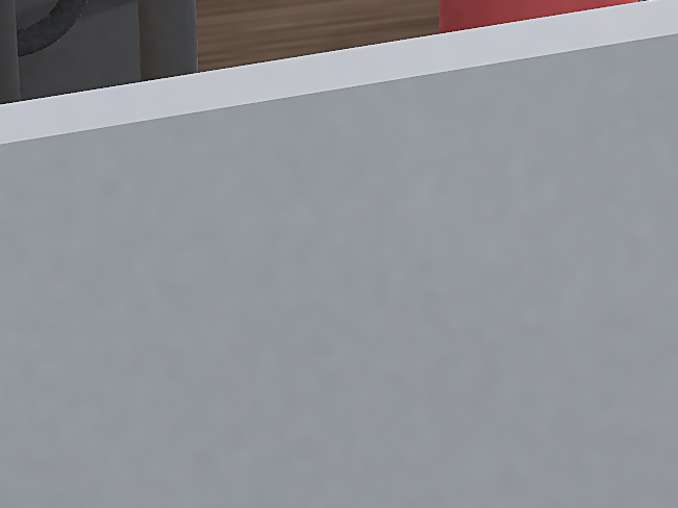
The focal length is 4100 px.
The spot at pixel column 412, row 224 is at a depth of 108.6 centimetres.
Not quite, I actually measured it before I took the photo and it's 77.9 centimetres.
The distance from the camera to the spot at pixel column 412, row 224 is 77.9 centimetres.
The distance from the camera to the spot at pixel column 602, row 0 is 110 centimetres.
